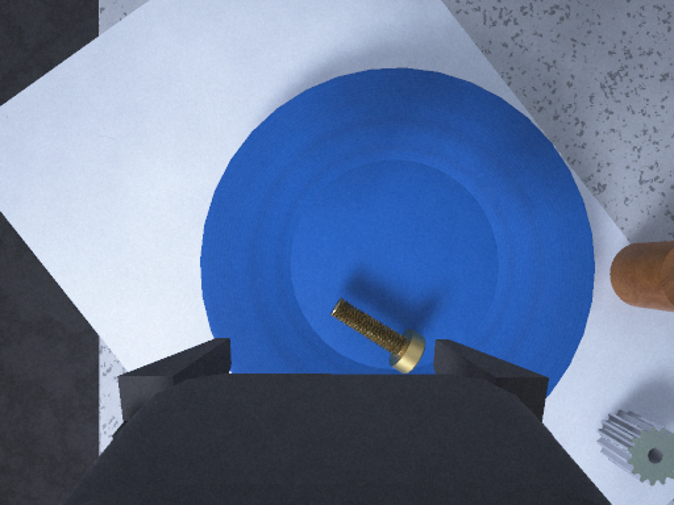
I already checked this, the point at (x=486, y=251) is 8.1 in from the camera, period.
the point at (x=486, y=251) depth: 8.1 in
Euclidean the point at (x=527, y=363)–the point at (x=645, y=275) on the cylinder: 3.1 in
